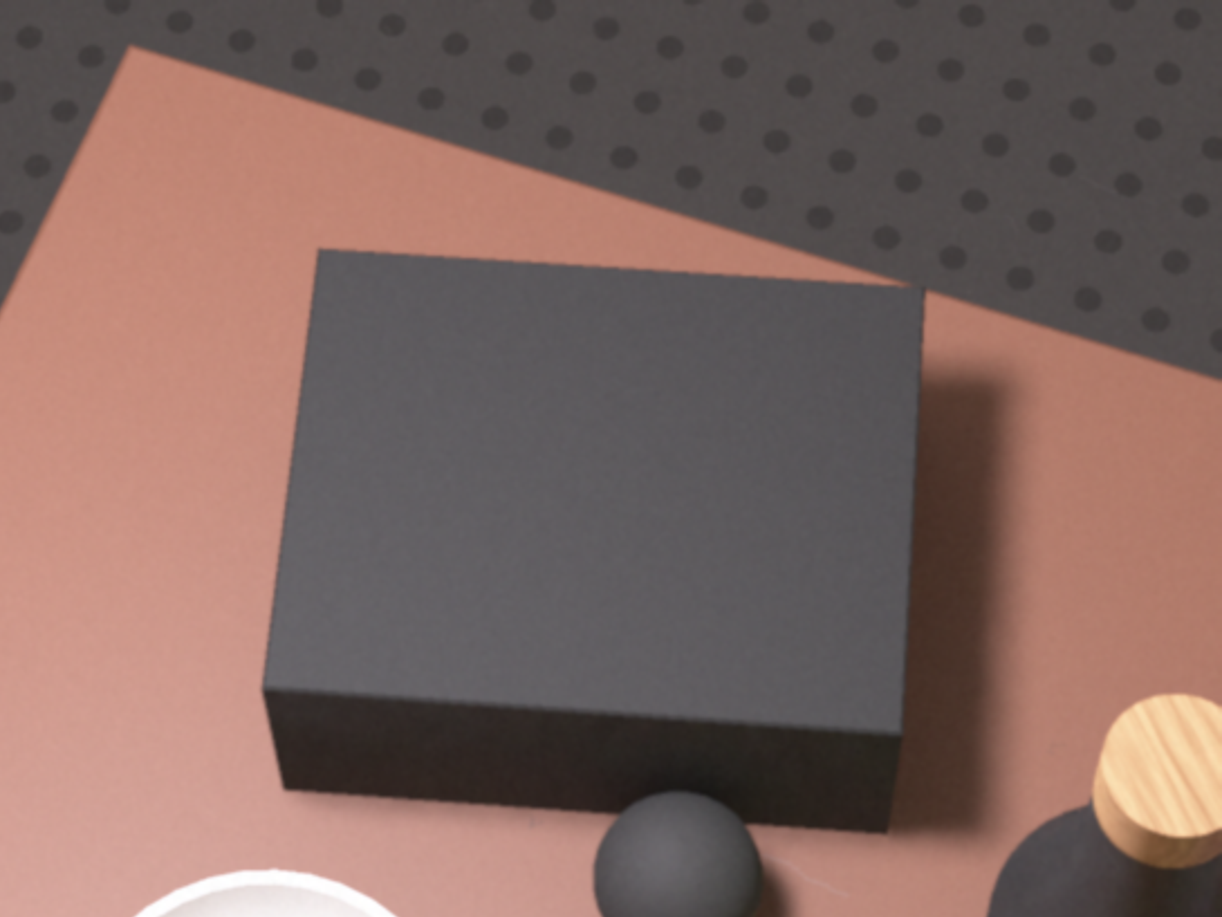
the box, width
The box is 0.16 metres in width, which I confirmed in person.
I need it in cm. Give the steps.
Physical size ≈ 16.0 cm (your figure)
No estimate is needed, so the answer is 16.0 cm.
